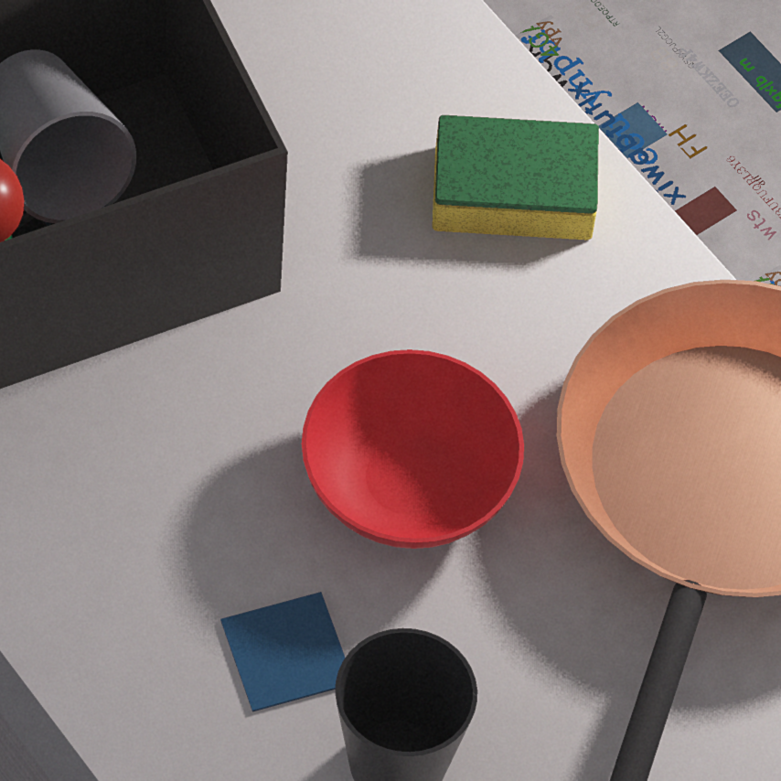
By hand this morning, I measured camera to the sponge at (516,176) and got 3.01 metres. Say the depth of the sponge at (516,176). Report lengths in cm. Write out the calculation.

Distance from the camera ≈ 301.0 cm (your figure)
There's nothing to calculate: the depth is 301.0 cm.
